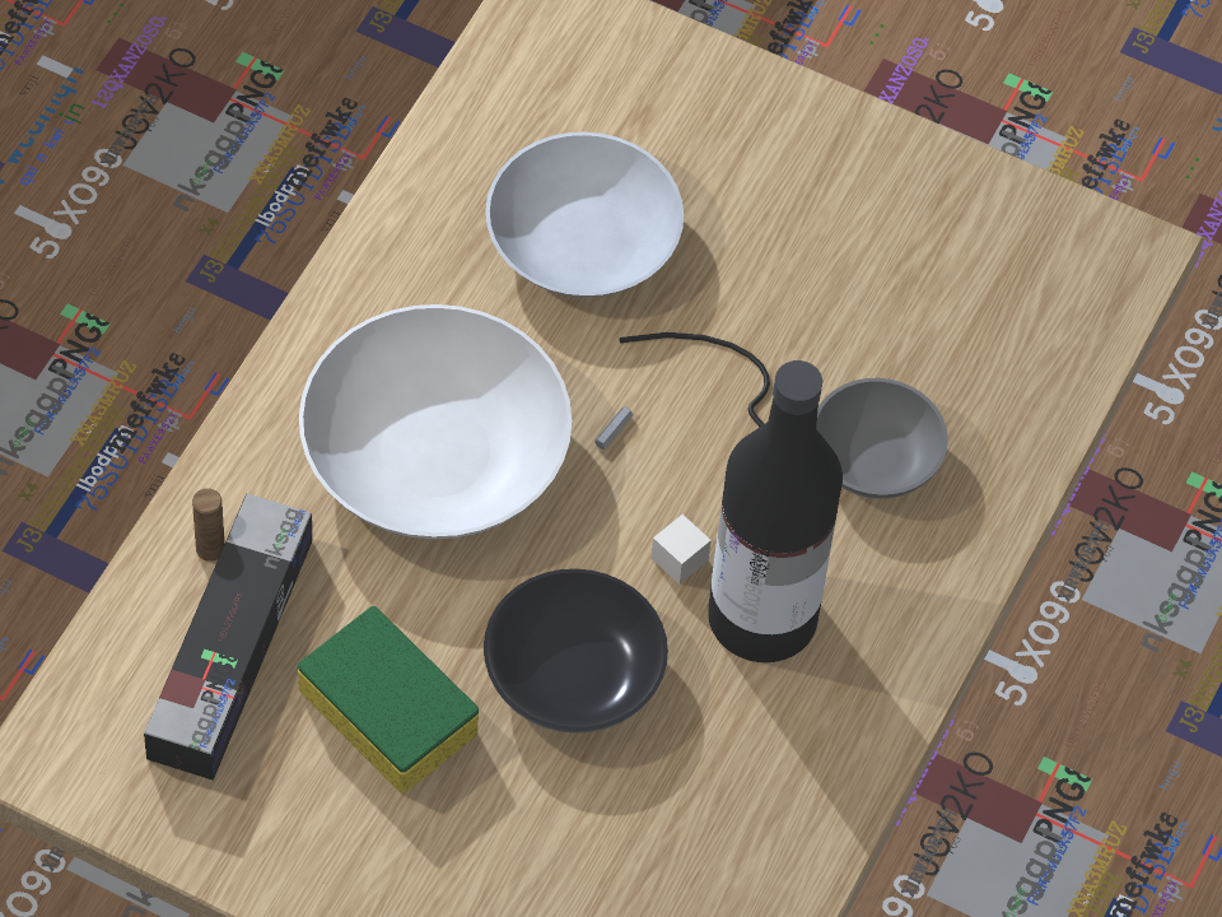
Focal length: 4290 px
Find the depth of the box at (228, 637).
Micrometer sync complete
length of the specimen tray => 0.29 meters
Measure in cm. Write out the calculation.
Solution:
Physical size ~ 20.3 cm
Endpoints: (174, 767), (283, 504)
Apparent size = sqrt((283 - 174)**2 + (767 - 504)**2) = 285 px
Distance from the camera = focal length * physical size / apparent size = 4290 * 20.3 / 285 = 305.6 cm
